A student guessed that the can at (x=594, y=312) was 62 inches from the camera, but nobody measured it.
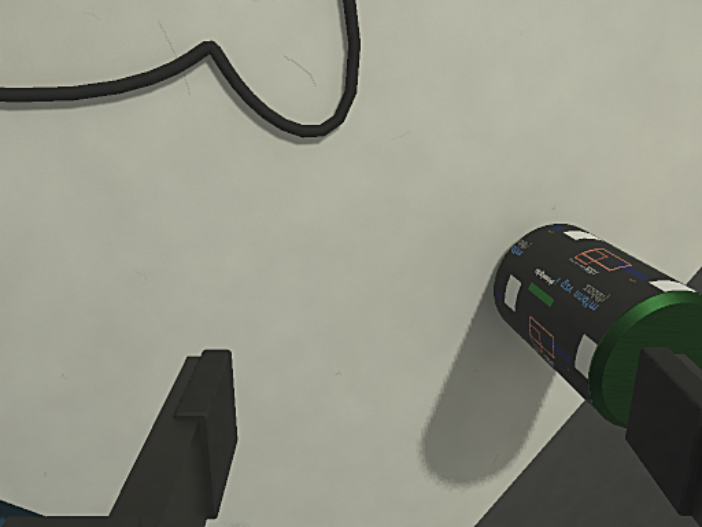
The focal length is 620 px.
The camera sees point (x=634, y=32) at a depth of 13.6 inches.
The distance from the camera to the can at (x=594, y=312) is 11.5 inches.
